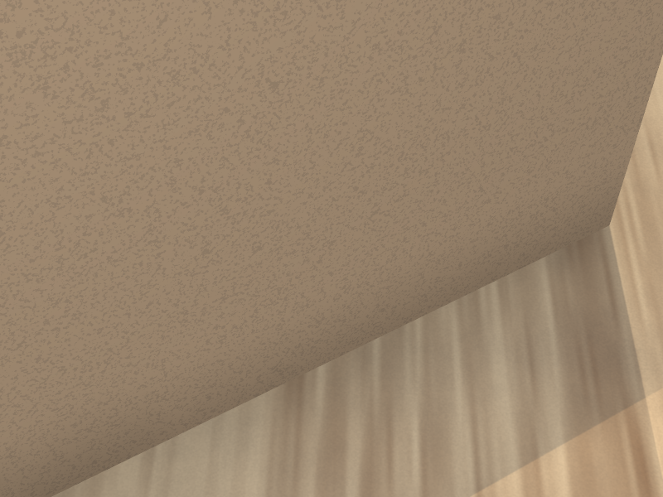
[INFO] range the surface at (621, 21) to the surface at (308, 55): 10.3 centimetres
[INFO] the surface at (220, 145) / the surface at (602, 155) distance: 14.7 centimetres
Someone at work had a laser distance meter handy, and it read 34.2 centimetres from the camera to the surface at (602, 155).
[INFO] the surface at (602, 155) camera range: 34.2 centimetres
